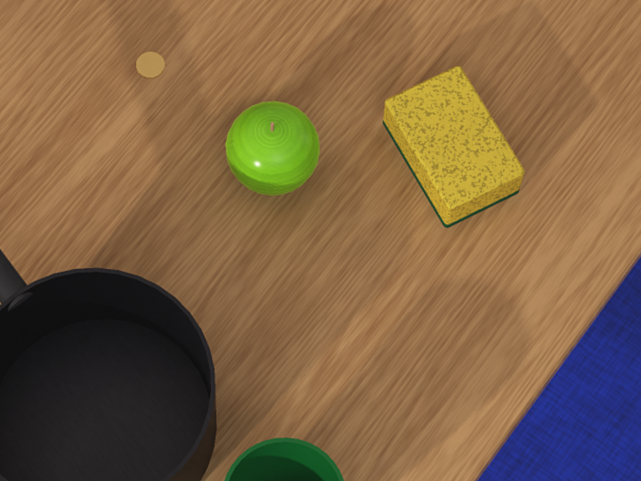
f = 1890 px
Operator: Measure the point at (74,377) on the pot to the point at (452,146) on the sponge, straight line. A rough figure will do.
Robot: 0.3 m
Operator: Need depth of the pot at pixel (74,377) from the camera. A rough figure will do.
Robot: 1.4 m
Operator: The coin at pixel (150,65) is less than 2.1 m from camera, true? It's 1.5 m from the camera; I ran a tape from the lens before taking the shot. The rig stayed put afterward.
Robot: Yep
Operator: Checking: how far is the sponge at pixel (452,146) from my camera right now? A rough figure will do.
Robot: 1.4 m
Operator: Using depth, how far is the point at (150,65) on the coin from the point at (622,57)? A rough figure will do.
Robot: 0.4 m
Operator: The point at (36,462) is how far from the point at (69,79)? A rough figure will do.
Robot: 0.3 m
